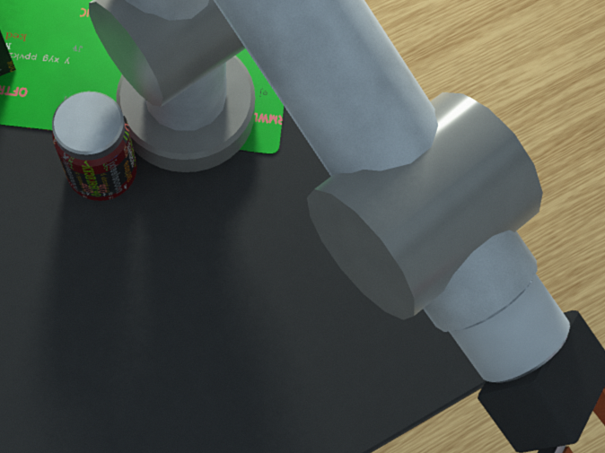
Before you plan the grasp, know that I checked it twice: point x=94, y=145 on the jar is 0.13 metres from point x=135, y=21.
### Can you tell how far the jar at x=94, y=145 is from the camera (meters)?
0.849

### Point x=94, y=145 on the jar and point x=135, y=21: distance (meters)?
0.13

